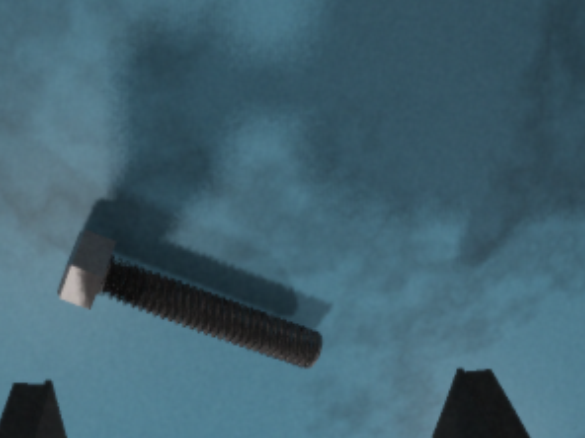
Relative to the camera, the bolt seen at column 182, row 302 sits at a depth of 4.5 inches.
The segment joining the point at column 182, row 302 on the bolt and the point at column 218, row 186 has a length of 1 inch.
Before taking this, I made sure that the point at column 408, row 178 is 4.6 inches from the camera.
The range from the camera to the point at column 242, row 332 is 4.5 inches.
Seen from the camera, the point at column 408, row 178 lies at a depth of 4.6 inches.
